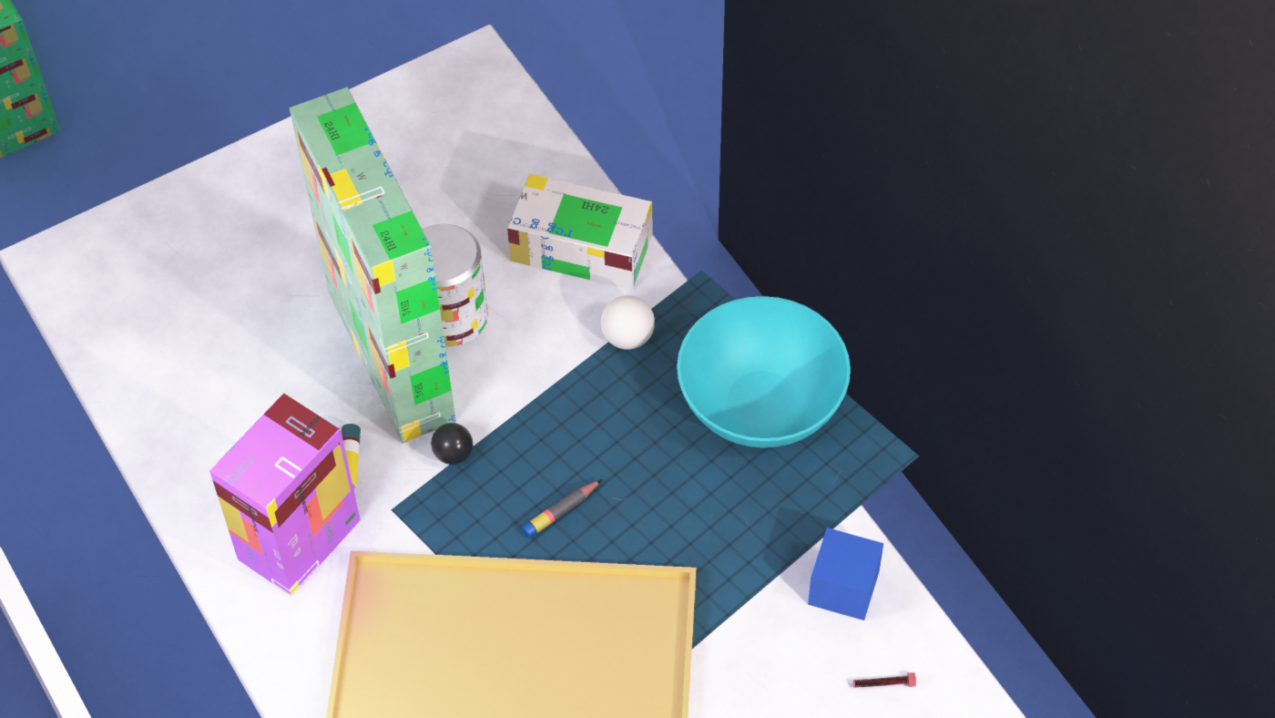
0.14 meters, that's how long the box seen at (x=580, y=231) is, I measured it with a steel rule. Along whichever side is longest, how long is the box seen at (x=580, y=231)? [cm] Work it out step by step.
Physical size = 14.0 cm (given)
There's nothing to calculate: the length is 14.0 cm.
